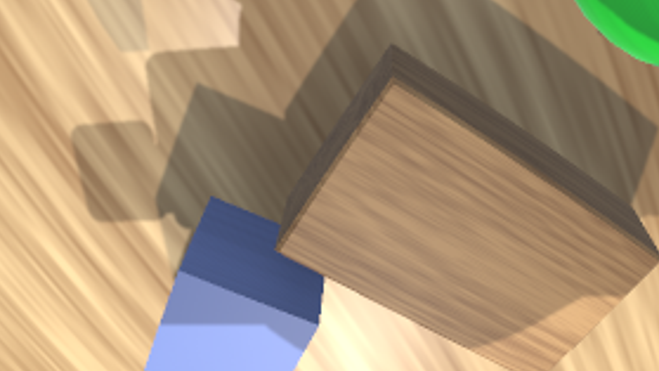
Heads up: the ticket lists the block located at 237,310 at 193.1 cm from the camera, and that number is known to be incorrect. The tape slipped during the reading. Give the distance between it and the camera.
15.8 cm.
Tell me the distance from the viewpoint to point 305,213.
15.3 cm.
